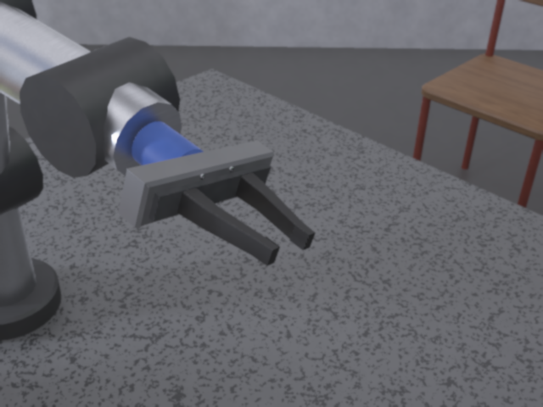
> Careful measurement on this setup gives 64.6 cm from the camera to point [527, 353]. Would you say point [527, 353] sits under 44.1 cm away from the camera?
no
